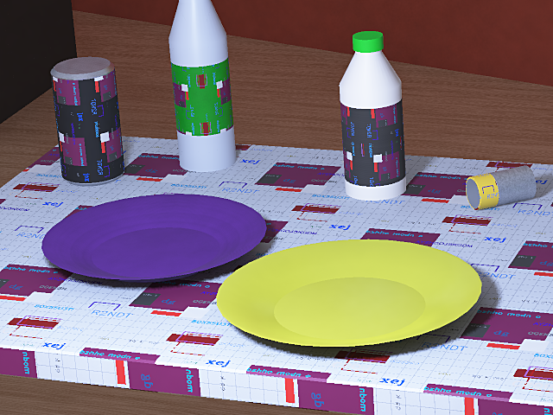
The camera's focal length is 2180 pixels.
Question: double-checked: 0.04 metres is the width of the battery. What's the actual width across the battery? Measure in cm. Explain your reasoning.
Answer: Real span ≈ 4.0 cm (from the question)
Answer: 4.0 cm
